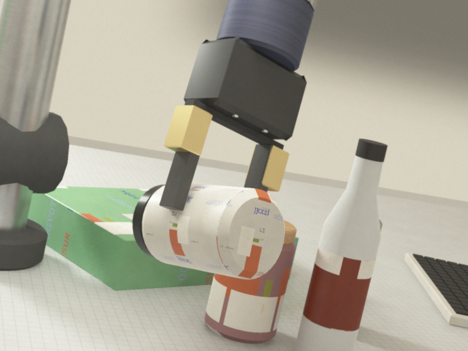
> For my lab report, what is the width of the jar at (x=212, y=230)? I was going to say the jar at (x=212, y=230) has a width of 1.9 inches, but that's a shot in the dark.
That'd be about 2.6 inches.
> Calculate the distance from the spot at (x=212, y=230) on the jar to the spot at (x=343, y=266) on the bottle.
roughly 10.8 inches
